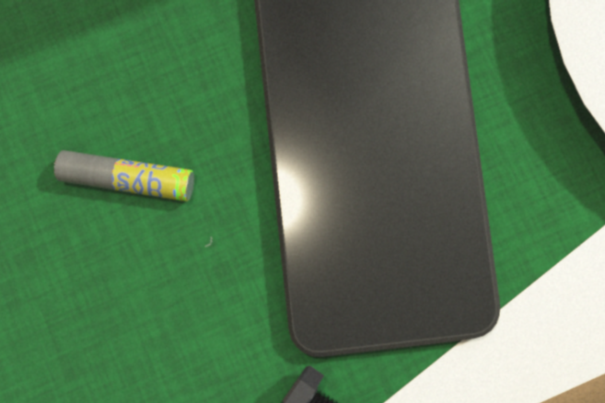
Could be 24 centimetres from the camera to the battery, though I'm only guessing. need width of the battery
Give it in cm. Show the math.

Distance ≈ 22.8 cm
Edges: (121, 190), (126, 160)
Apparent span = √((126 − 121)² + (190 − 160)²) = 30 px
Focal length ≈ 690 px
Actual span = distance × apparent span / focal length = 22.8 × 30 / 690 = 1.0 cm
